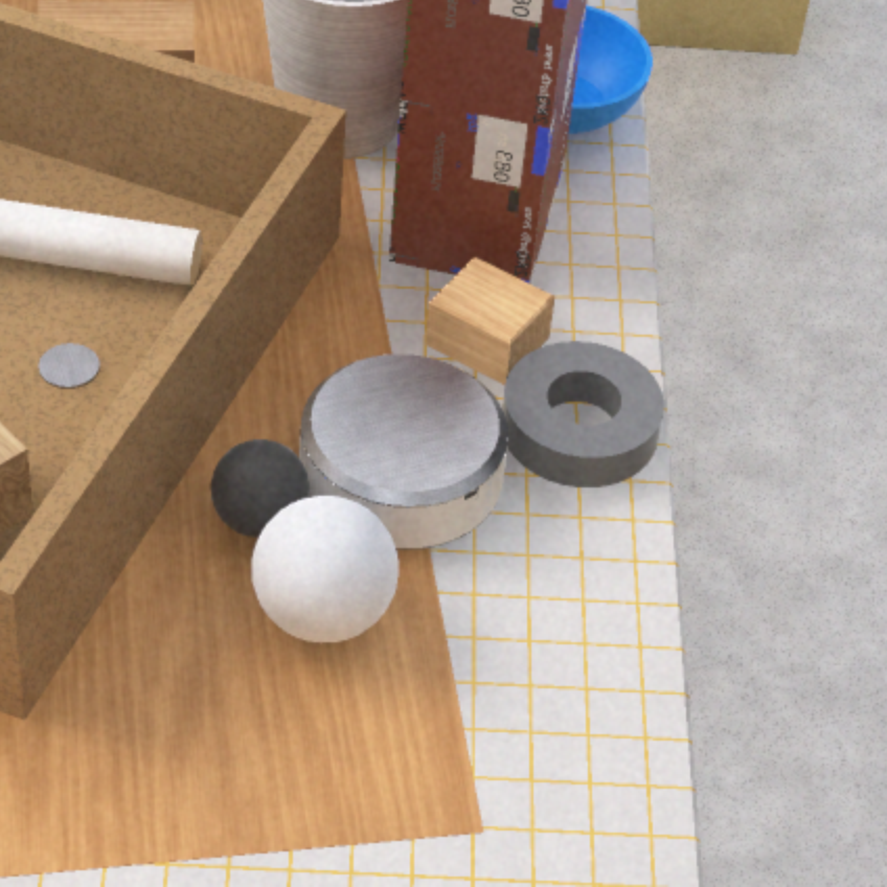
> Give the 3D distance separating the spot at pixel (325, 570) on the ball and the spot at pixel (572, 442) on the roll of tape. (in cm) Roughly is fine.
roughly 15 centimeters
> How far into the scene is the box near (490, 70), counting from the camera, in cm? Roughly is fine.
roughly 99 centimeters
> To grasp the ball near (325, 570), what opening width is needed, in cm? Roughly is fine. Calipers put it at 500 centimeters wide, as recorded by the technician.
Roughly 5 centimeters. The 500 centimeters figure must have the wrong number or unit.
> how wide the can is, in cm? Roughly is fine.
roughly 8 centimeters
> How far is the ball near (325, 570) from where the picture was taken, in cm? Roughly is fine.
roughly 88 centimeters
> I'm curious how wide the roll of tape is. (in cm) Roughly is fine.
roughly 7 centimeters
